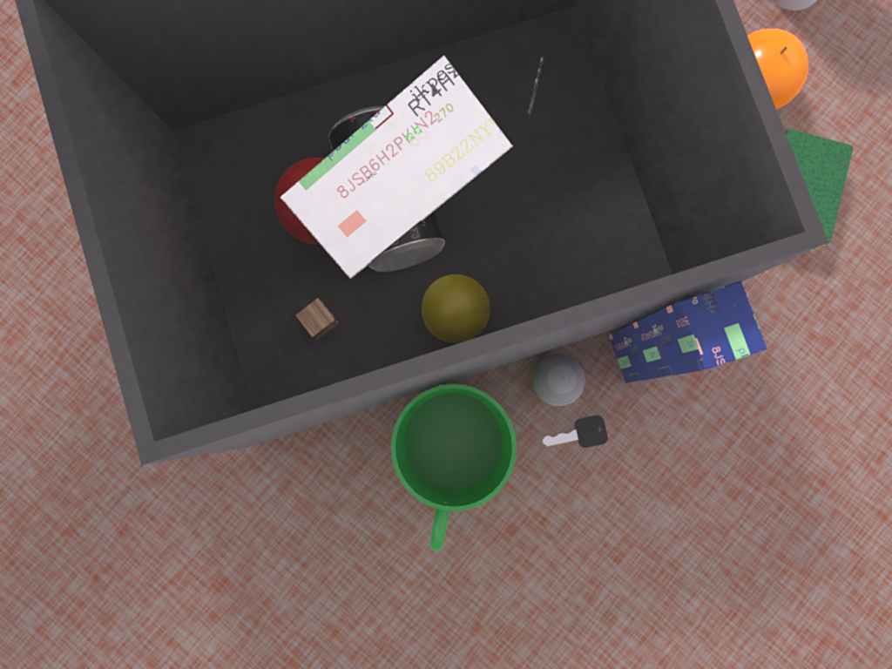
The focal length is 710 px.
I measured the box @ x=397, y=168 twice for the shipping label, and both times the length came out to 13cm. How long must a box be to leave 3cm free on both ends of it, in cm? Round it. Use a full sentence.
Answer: That would be 19cm.
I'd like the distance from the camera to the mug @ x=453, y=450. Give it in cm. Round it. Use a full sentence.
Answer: The distance from the camera to the mug @ x=453, y=450 is 59cm.
